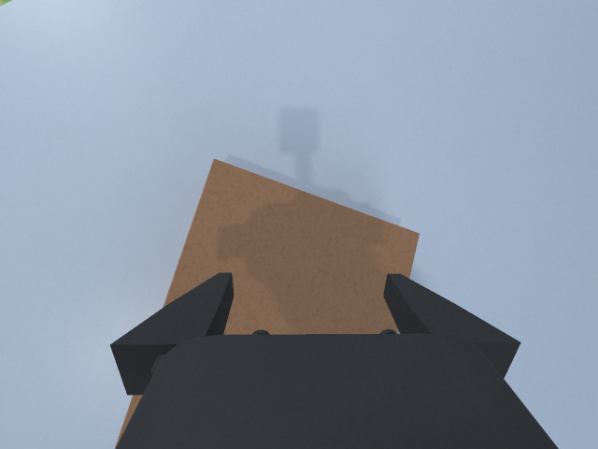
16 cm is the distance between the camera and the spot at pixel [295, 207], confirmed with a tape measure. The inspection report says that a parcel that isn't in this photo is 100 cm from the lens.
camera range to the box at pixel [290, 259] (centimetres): 16
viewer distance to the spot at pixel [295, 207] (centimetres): 16
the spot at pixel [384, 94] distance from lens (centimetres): 22
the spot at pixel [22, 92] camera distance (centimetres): 15
